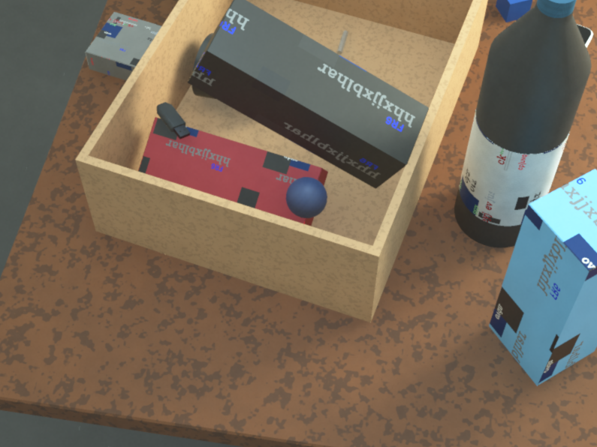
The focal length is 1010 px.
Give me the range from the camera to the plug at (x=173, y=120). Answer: 1008 mm
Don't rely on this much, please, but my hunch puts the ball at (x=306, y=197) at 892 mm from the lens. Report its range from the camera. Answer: 950 mm
